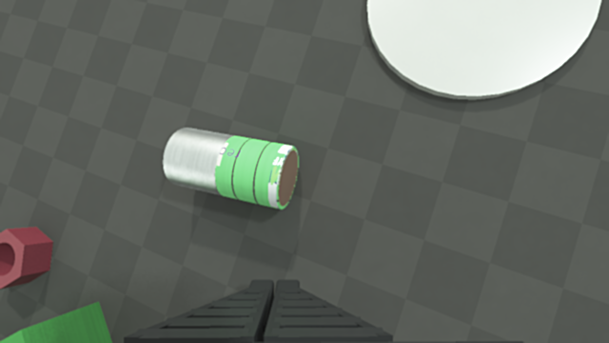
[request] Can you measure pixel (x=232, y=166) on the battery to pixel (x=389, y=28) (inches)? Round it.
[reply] The segment joining pixel (x=232, y=166) on the battery and pixel (x=389, y=28) has a length of 4 inches.
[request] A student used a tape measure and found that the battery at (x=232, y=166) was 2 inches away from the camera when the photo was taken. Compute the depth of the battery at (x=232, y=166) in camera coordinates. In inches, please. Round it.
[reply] Measured from the camera, the battery at (x=232, y=166) is 2 inches away.
